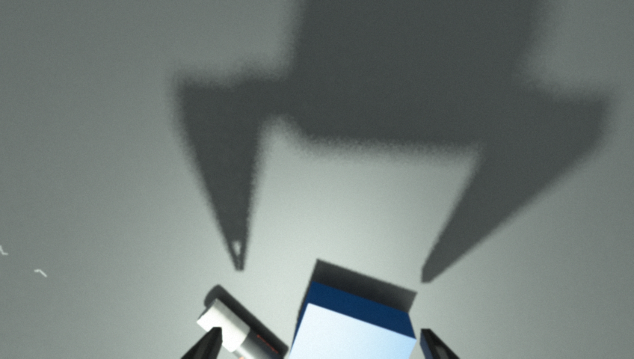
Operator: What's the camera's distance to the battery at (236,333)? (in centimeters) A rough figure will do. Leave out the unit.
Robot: 18
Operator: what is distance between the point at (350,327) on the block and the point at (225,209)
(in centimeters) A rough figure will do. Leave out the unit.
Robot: 8
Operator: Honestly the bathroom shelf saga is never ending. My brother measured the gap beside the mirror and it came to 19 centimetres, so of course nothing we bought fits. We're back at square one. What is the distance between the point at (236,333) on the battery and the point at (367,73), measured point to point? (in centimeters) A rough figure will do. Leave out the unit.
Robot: 14
